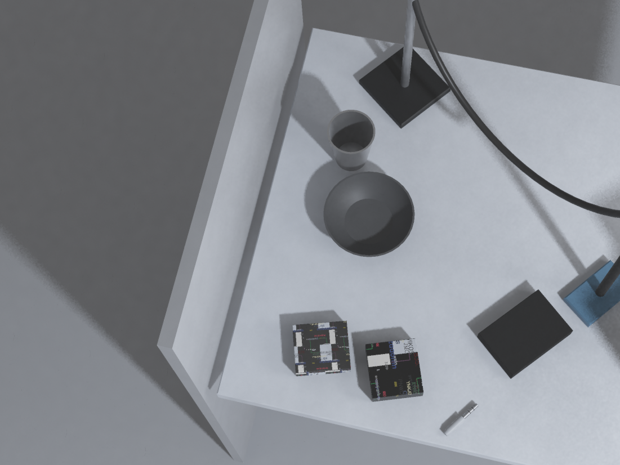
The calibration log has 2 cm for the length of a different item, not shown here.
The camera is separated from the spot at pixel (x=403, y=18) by 274 cm.
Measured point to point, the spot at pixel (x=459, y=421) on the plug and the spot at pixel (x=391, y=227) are 32 cm apart.
